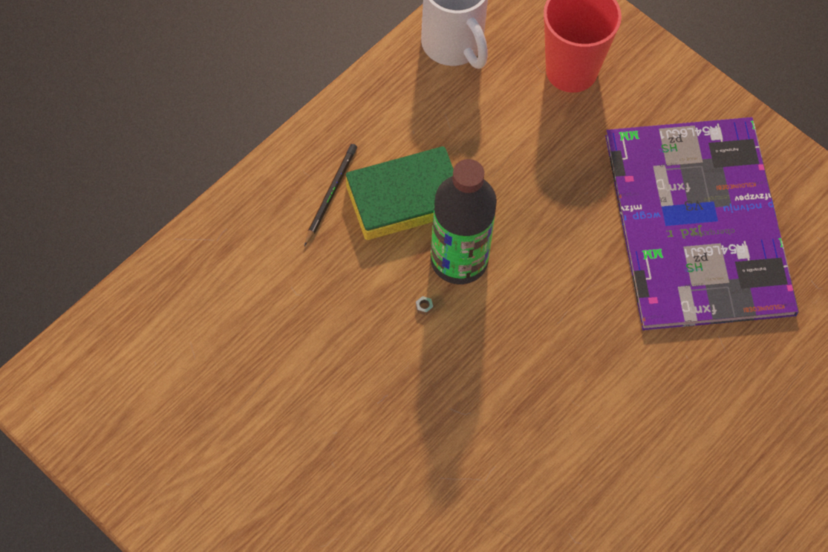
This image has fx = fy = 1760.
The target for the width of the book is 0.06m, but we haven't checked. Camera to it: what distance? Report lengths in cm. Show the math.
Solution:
Real size ~ 16.3 cm
Opposite edges: (624, 237), (774, 209)
Size in the image = sqrt((774 - 624)**2 + (237 - 209)**2) = 153 px
Distance from the camera = focal length * real size / size in the image = 1760 * 16.3 / 153 = 187.5 cm
